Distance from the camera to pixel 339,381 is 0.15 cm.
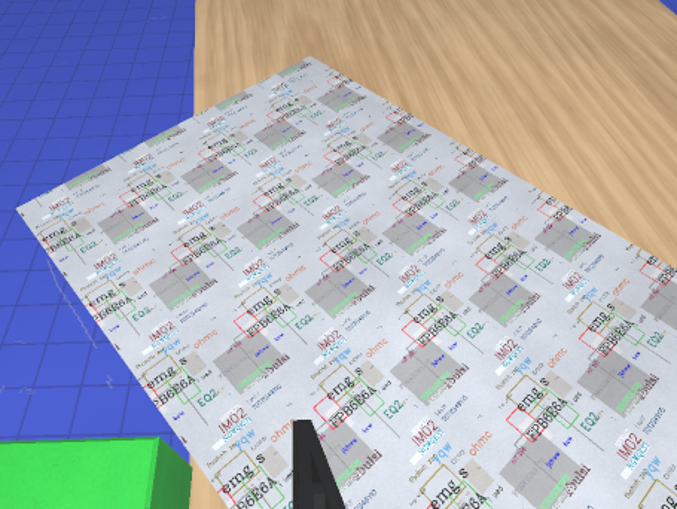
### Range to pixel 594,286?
20.5 cm

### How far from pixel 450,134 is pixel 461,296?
11.1 cm

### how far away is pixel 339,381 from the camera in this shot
About 16.8 cm, going by the photo. Is 0.15 cm a typo?

